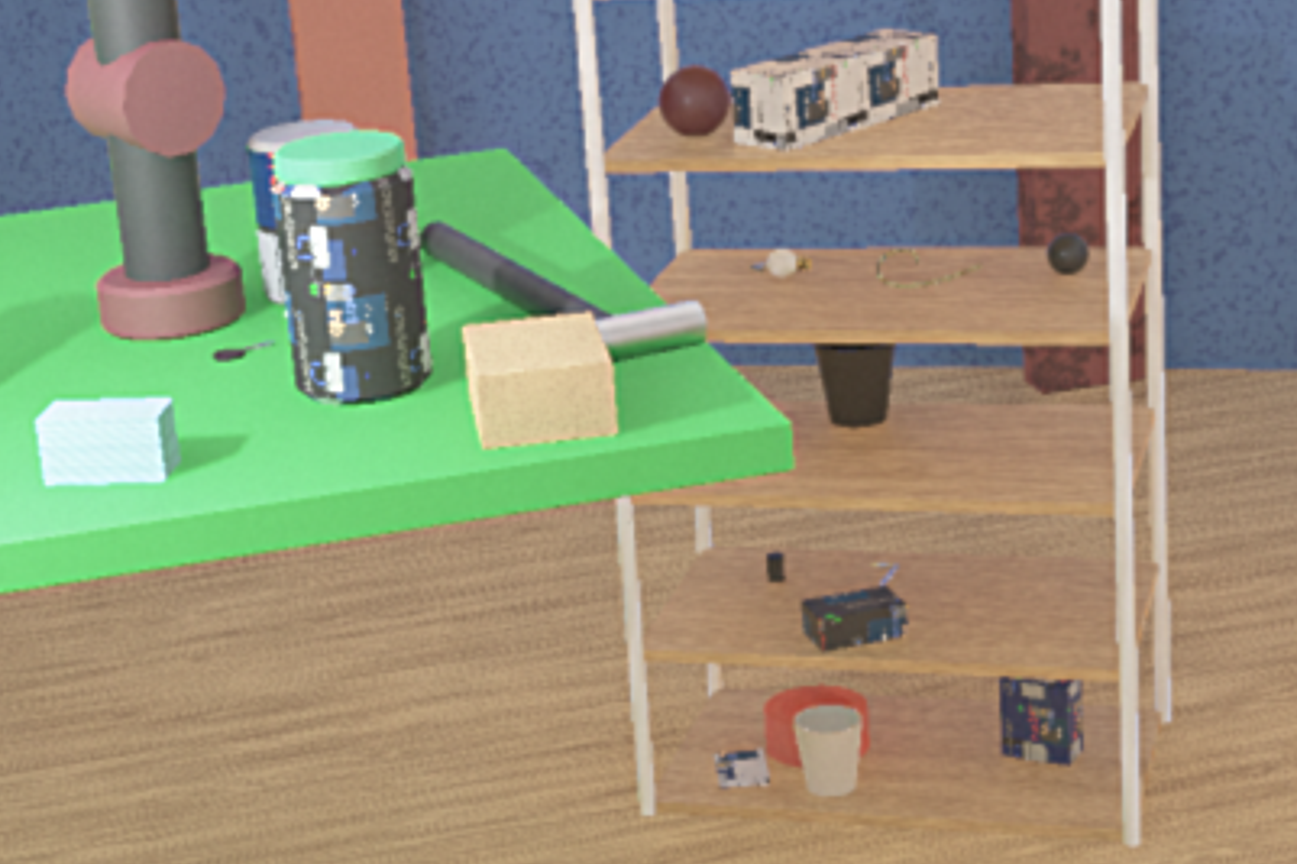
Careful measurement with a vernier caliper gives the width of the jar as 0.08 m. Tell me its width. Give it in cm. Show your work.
Actual size = 8.0 cm (your figure)
No estimate is needed, so the answer is 8.0 cm.
